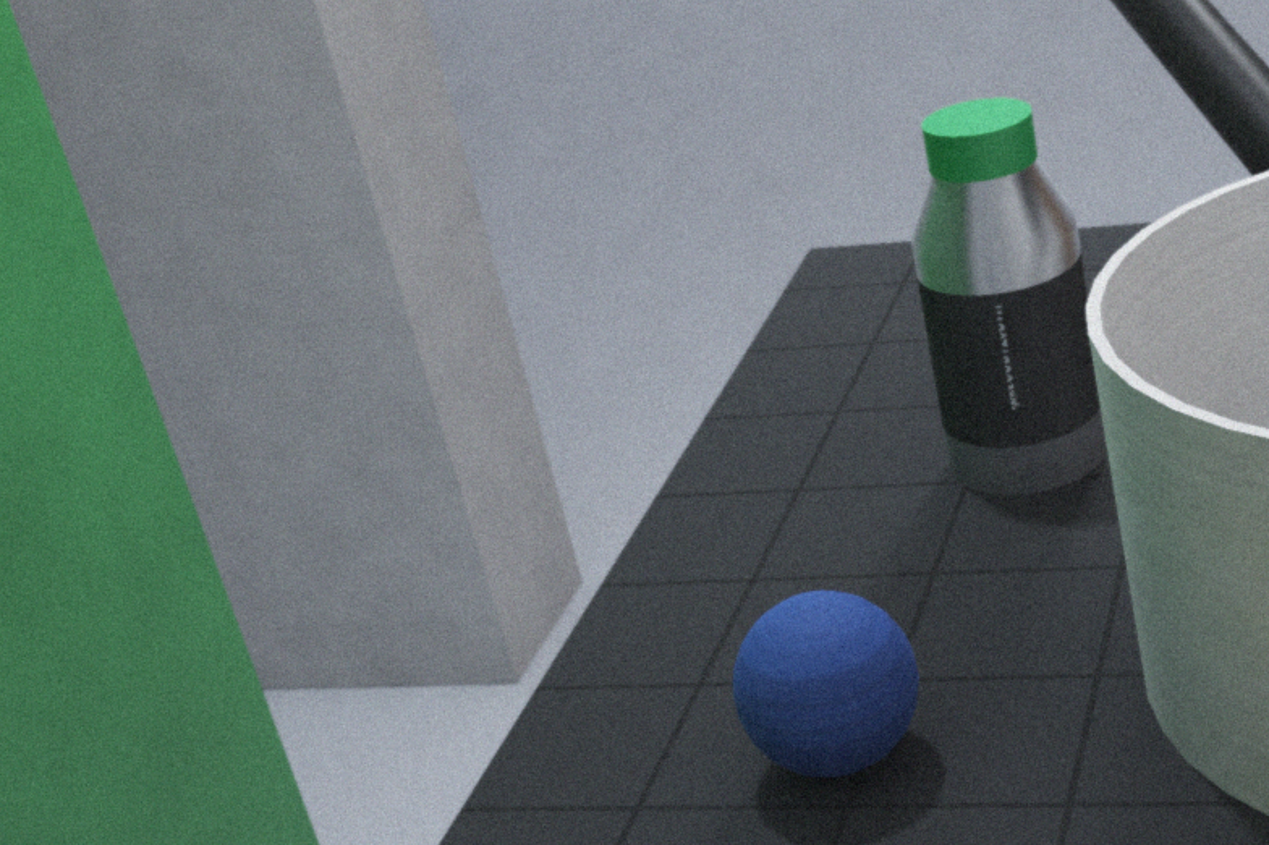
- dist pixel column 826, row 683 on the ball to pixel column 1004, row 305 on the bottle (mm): 147
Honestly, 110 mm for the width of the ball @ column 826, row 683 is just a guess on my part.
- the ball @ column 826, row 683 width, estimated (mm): 41
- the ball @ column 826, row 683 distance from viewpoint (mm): 460
